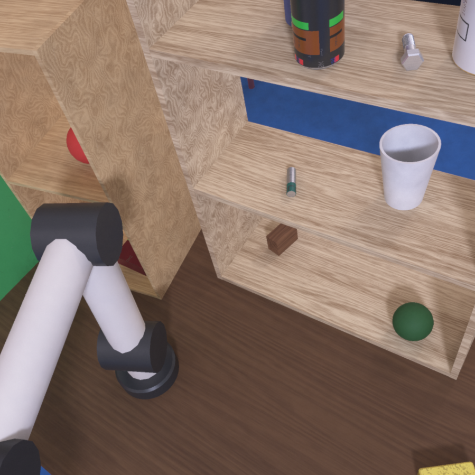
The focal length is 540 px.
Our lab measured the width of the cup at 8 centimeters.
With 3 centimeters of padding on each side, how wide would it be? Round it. 14 centimeters
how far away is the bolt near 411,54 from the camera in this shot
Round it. 62 centimeters
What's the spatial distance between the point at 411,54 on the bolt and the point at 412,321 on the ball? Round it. 53 centimeters
